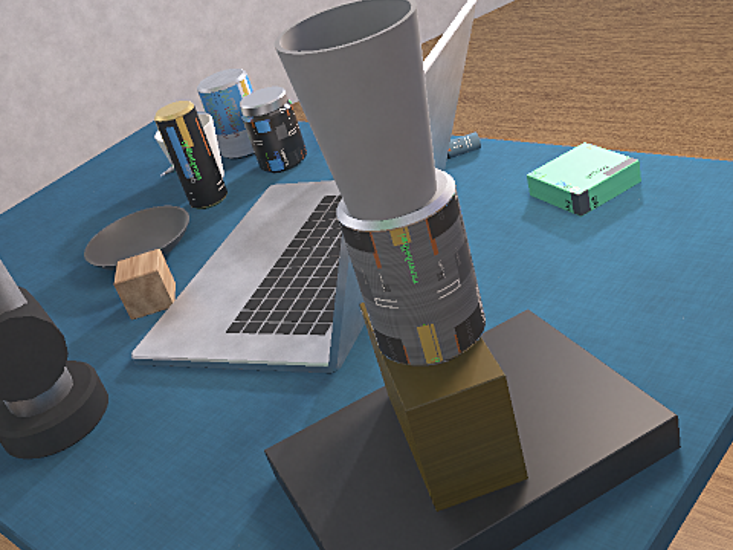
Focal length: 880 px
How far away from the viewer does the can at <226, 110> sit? About 121.6 cm from the camera.
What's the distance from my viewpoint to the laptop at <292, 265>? It's 94.1 cm away.
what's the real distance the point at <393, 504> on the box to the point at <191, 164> About 64.2 cm apart.
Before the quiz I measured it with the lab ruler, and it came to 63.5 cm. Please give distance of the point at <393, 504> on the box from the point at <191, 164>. It comes to 63.5 cm.
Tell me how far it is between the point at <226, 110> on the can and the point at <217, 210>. It comes to 16.2 cm.
